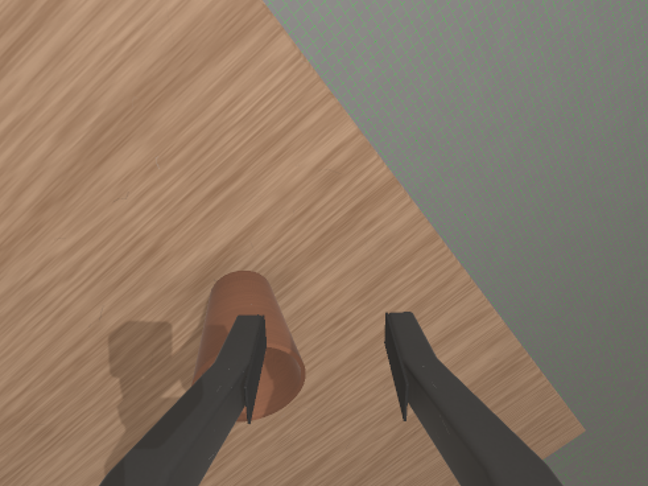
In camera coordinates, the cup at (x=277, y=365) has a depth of 11 in.
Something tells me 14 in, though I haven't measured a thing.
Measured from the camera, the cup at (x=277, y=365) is 11 in away.
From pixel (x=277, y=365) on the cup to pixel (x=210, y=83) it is 7.7 in.
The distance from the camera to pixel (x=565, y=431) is 23.9 in.
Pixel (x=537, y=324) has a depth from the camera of 62.5 in.
